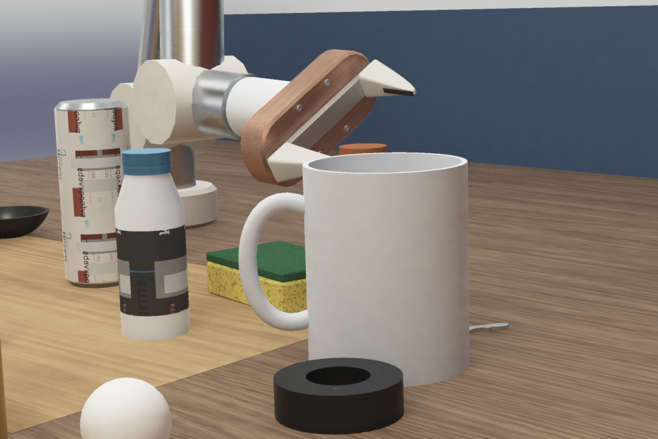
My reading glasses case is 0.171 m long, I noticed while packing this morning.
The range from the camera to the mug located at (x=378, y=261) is 0.65 m.
